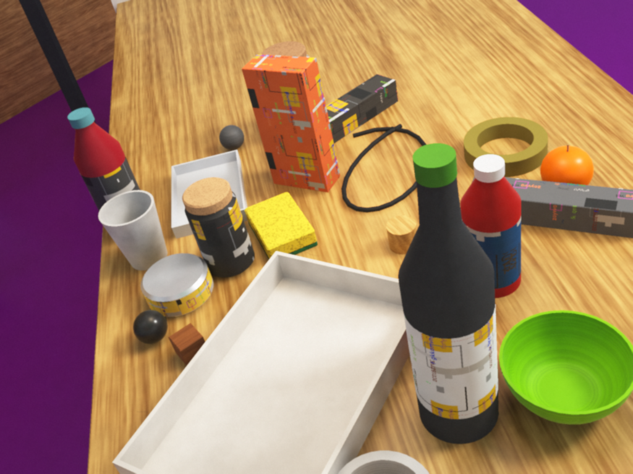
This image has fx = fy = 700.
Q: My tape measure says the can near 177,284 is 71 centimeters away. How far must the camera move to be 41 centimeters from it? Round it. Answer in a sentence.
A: That would be 30 centimeters.
